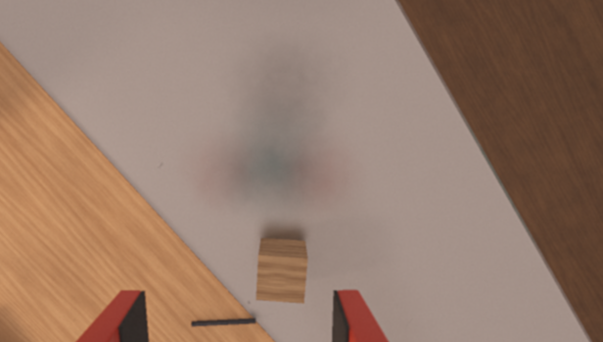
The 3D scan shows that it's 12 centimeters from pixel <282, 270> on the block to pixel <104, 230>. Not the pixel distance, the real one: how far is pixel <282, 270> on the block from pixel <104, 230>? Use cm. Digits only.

12

